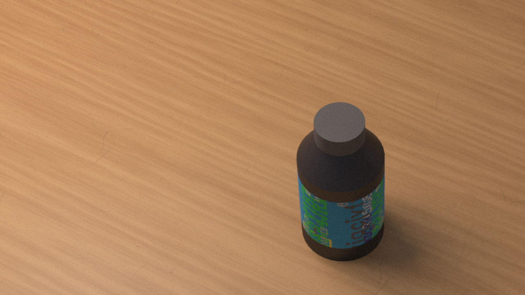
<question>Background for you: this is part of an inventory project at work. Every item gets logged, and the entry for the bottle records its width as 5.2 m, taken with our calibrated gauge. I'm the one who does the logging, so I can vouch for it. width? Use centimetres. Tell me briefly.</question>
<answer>That 5.2 m doesn't fit this picture. I'd estimate 5.2 centimetres.</answer>
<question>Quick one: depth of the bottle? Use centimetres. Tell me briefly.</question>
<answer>The camera is 76.4 centimetres from the bottle.</answer>
